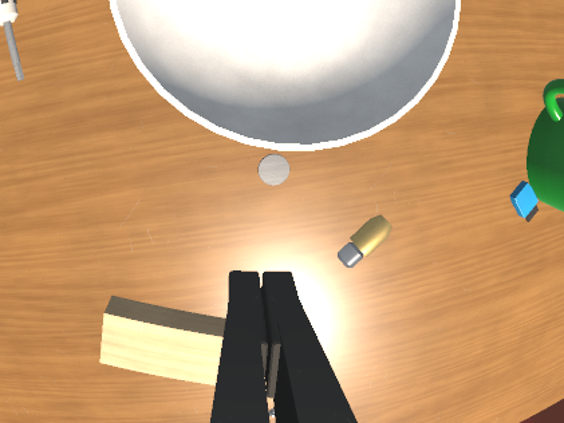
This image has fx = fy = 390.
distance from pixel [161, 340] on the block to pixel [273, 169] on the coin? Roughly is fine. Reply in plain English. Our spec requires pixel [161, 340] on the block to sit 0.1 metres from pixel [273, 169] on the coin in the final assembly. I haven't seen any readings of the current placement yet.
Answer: That's roughly 0.13 metres.
